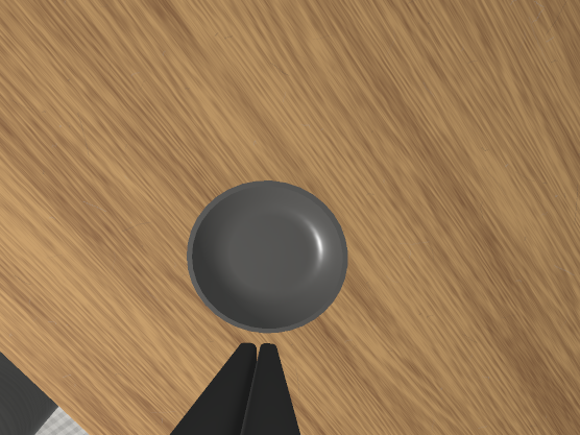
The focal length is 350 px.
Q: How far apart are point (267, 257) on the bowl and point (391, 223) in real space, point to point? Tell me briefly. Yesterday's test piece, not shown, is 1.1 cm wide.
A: Going straight from point (267, 257) on the bowl to point (391, 223) covers 7.6 cm.
